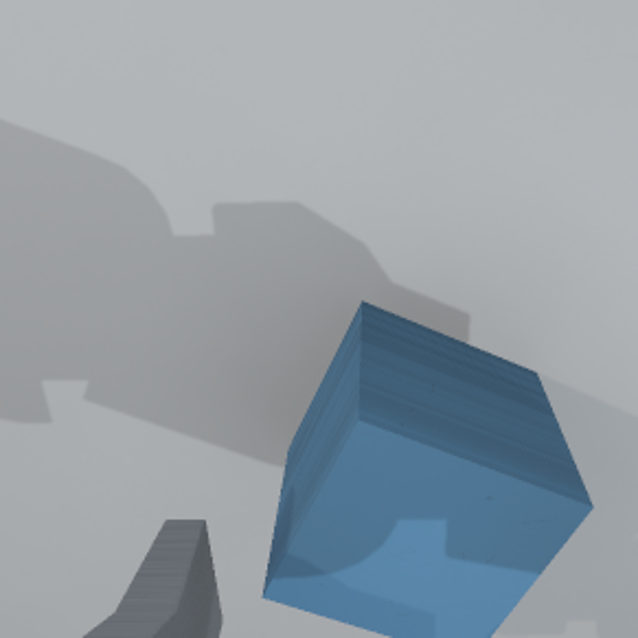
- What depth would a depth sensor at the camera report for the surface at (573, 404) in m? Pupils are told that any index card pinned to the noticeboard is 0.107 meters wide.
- 0.134 meters
